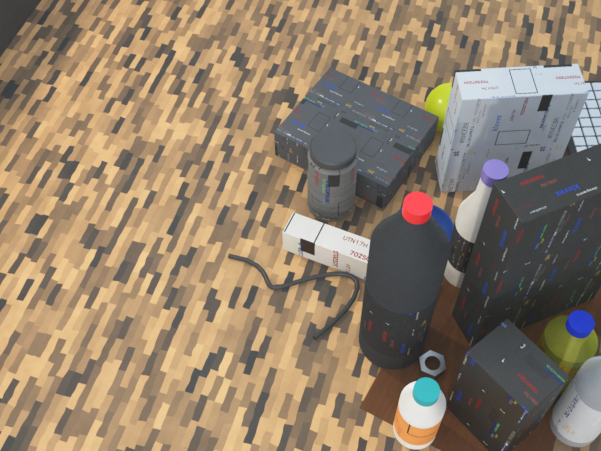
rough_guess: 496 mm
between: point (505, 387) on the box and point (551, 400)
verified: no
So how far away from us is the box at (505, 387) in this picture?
~869 mm

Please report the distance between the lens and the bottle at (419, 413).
~919 mm

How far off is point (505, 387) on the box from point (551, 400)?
~77 mm

